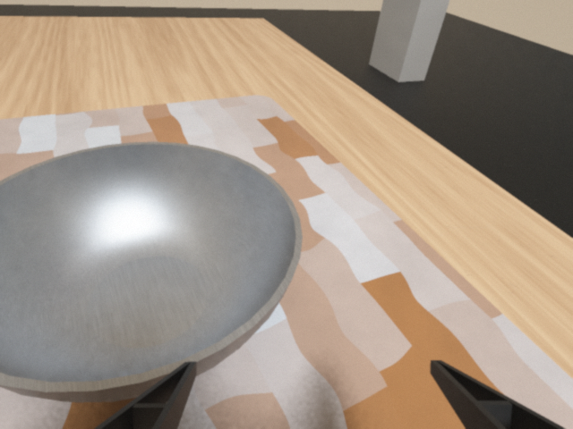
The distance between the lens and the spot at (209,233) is 22.9 centimeters.
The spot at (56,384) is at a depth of 11 centimeters.
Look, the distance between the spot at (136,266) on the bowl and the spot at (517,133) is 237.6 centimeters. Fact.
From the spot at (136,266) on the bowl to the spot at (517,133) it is 237.6 centimeters.
